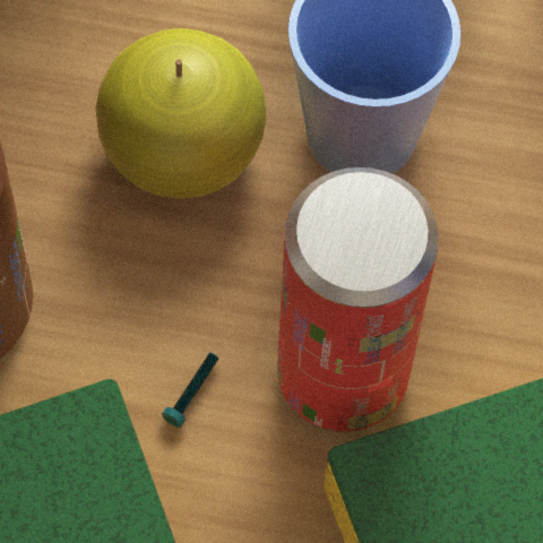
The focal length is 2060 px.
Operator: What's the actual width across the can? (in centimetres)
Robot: 5.2 cm
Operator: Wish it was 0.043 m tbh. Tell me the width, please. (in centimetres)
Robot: 5.2 cm
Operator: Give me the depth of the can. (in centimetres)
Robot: 69.8 cm
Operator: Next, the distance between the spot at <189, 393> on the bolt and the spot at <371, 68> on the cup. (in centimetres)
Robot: 16.1 cm
